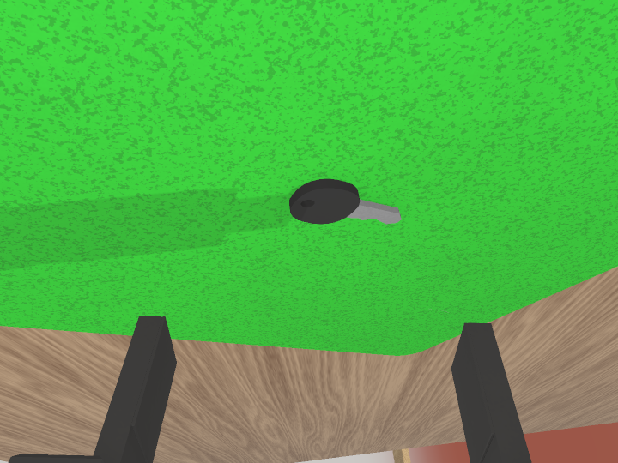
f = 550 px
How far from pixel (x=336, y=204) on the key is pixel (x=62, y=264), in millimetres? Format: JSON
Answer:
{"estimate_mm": 93}
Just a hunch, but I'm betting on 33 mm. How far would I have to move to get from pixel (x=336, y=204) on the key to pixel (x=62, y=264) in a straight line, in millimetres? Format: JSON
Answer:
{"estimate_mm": 93}
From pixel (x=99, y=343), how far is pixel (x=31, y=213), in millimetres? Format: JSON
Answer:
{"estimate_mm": 117}
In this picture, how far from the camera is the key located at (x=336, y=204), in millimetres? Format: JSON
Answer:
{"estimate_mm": 161}
